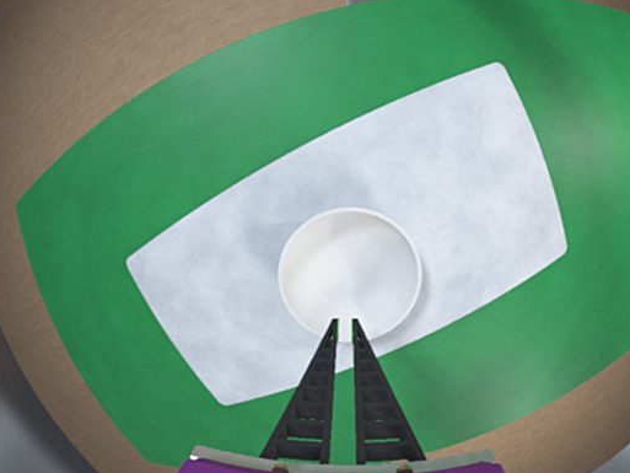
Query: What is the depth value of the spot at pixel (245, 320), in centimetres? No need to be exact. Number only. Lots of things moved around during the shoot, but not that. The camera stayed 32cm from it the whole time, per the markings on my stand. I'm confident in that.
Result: 32
